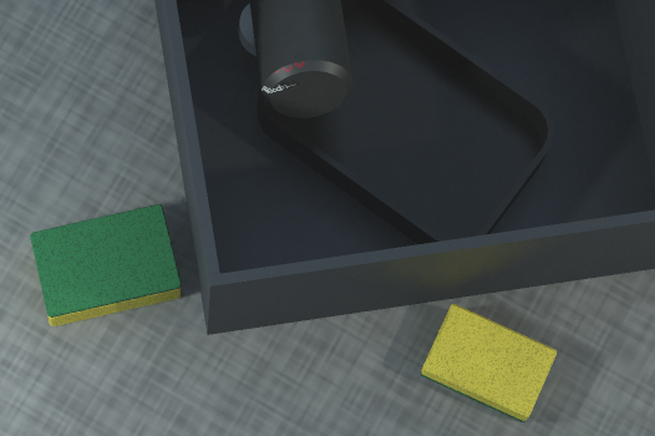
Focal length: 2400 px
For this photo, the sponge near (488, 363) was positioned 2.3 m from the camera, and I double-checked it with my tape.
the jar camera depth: 2.23 m
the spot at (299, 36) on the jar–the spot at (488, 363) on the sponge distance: 0.37 m
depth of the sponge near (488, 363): 2.3 m
